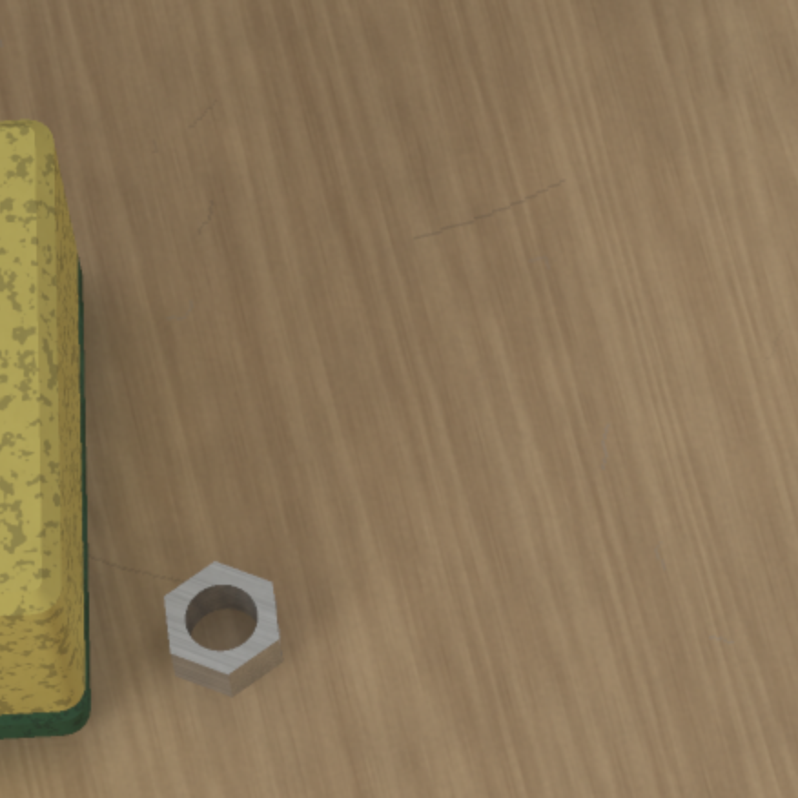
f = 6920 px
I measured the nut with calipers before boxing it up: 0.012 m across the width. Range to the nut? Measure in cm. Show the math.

True size = 1.2 cm, as given
Opposite edges: (170, 636), (278, 622)
Apparent size = √((278 - 170)² + (636 - 622)²) = 109 px
Distance from the camera = focal length × true size / apparent size = 6920 × 1.2 / 109 = 76.2 cm
